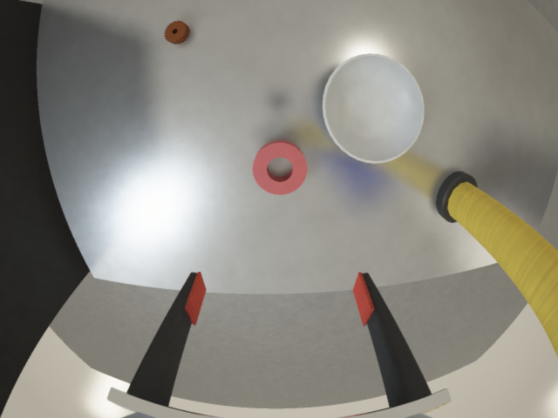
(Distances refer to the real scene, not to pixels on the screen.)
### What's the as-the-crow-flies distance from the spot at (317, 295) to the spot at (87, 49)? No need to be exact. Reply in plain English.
Close to 160 centimetres.

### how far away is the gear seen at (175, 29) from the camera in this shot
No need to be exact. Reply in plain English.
It's 20 centimetres away.

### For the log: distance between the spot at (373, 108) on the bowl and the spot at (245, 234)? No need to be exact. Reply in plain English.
About 26 centimetres, straight-line.

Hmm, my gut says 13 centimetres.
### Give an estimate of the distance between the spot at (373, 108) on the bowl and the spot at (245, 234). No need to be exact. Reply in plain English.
Just about 26 centimetres.

